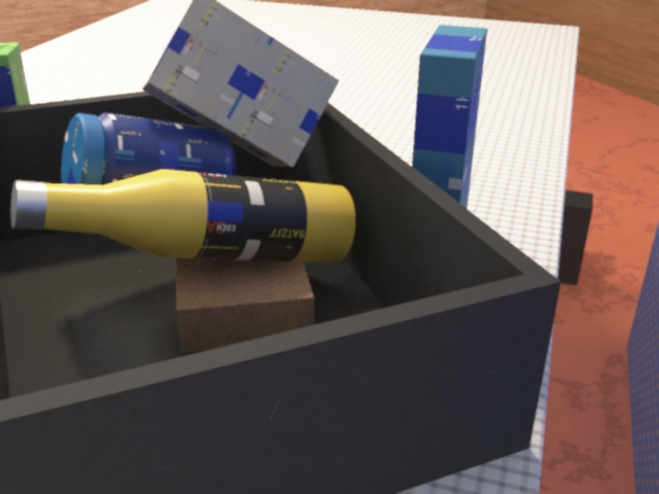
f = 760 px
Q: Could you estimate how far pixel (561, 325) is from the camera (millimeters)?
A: 1761 millimetres
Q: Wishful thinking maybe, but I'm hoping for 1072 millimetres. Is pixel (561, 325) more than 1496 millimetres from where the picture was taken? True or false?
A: true
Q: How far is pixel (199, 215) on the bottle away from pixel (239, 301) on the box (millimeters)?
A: 67 millimetres
